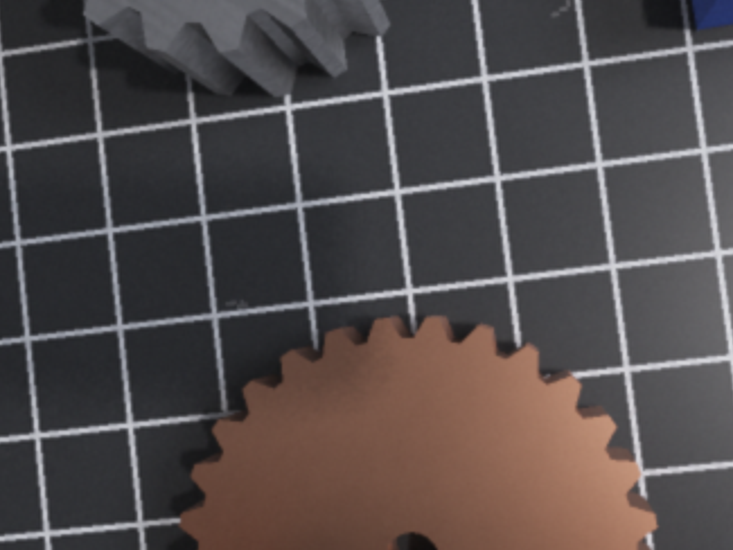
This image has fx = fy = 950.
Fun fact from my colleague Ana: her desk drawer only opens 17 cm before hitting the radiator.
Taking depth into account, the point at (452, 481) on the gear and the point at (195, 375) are 3.5 cm apart.
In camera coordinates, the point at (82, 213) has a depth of 12.2 cm.
